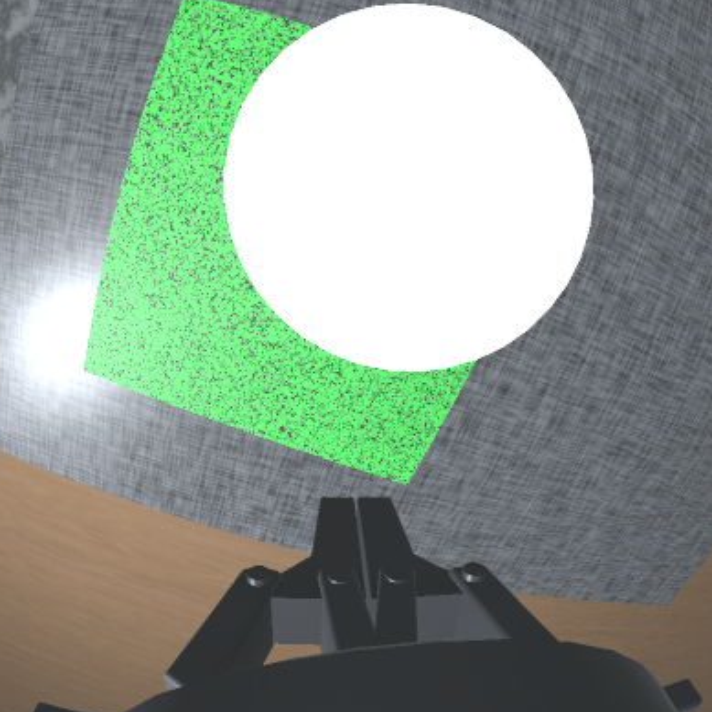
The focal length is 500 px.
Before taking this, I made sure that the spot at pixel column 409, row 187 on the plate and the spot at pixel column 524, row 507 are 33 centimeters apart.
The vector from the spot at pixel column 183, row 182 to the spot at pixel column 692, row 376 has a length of 49.5 centimeters.
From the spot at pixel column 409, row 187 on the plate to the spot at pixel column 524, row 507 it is 33 centimeters.
